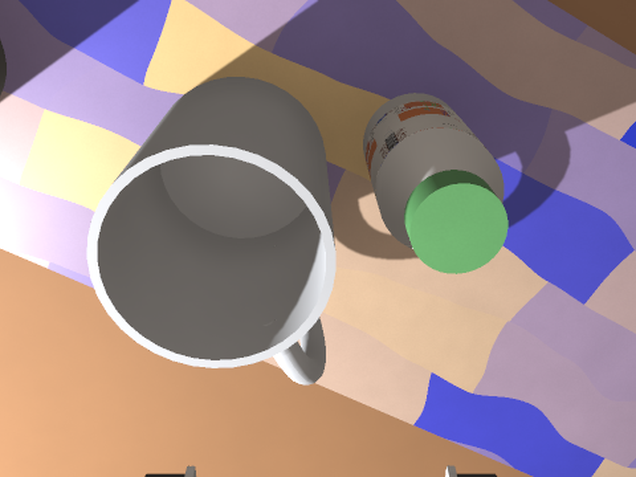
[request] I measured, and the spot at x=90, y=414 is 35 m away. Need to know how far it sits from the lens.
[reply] About 35.1 centimetres, going by the photo. Is 35 m a typo?
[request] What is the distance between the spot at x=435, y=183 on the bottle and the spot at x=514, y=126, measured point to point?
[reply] 10.4 centimetres
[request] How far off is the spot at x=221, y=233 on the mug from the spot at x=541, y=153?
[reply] 14.5 centimetres
